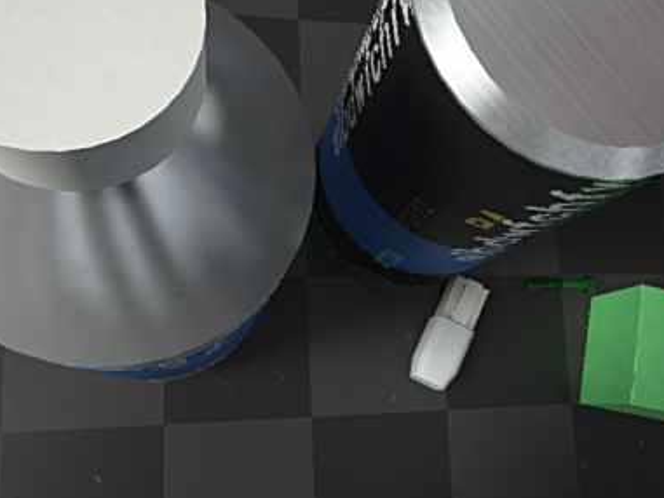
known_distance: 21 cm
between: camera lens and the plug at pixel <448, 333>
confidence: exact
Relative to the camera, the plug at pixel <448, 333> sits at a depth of 21 cm.
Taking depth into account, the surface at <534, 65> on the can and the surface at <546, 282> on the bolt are 13 cm apart.
